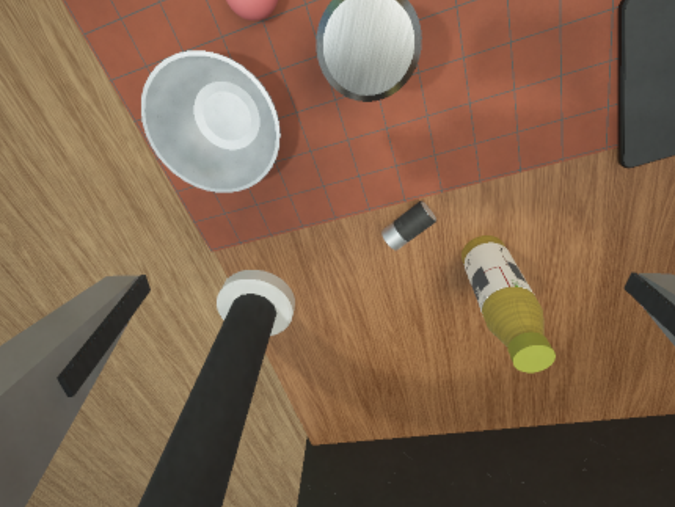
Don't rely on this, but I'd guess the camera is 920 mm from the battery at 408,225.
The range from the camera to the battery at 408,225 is 356 mm.
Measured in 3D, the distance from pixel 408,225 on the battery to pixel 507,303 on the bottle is 112 mm.
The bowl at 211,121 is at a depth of 336 mm.
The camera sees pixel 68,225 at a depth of 1247 mm.
